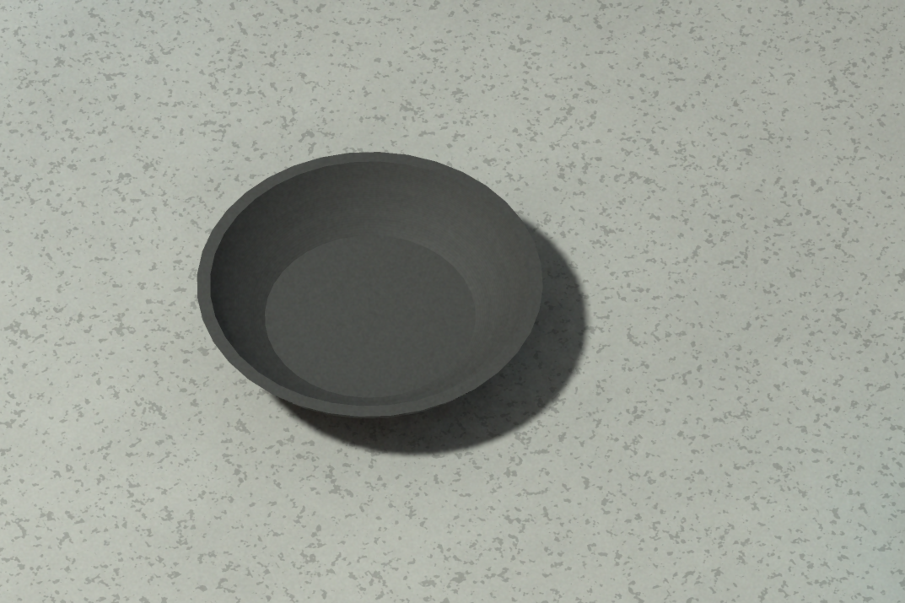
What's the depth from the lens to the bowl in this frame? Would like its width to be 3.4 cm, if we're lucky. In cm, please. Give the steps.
Actual span ~ 7.8 cm
Edges: (197, 285), (542, 285)
Apparent span = 542 - 197 = 345 px
Focal length ~ 4110 px
Distance from the camera = focal length * actual span / apparent span = 4110 * 7.8 / 345 = 92.9 cm
